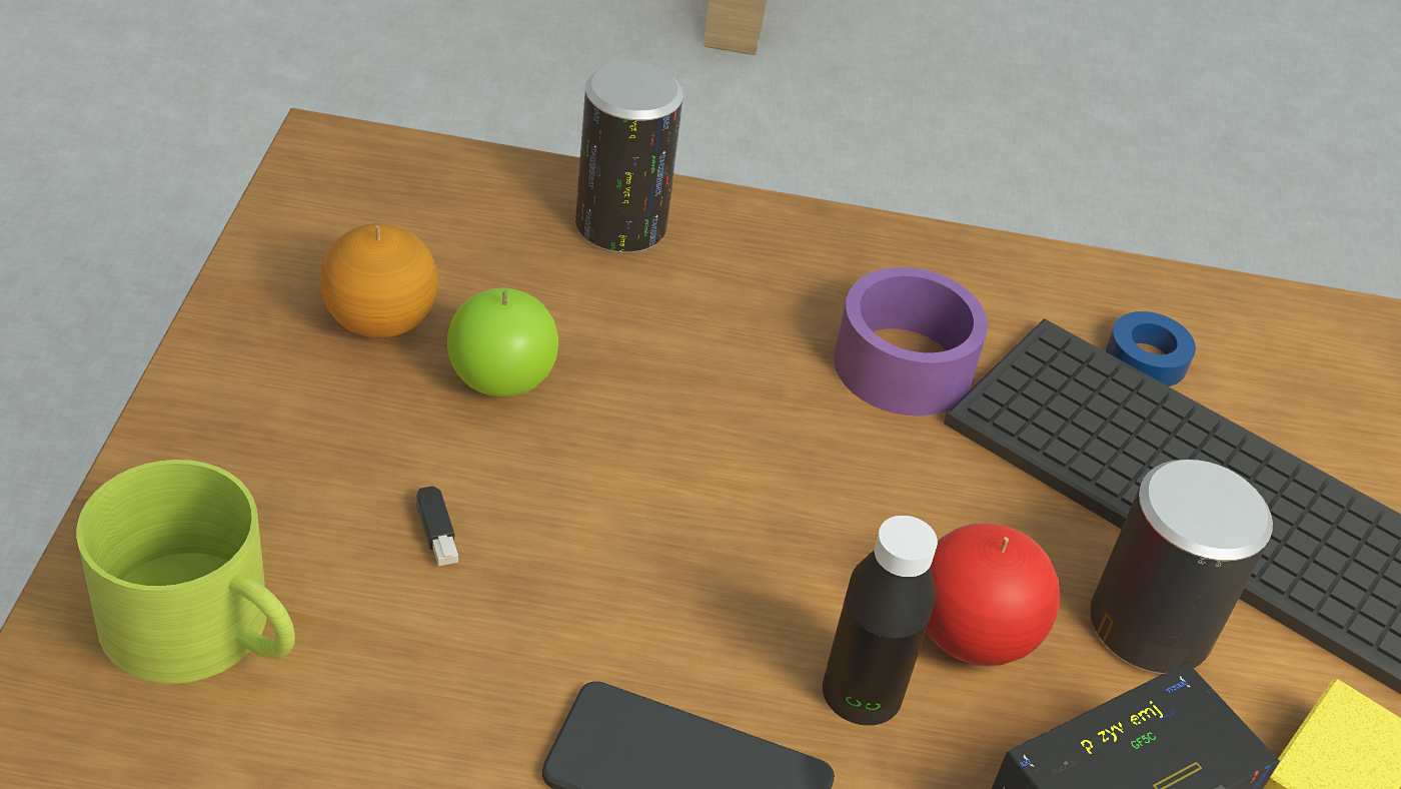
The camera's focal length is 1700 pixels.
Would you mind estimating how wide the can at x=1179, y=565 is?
around 72 millimeters
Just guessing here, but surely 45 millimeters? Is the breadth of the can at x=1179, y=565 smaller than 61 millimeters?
no
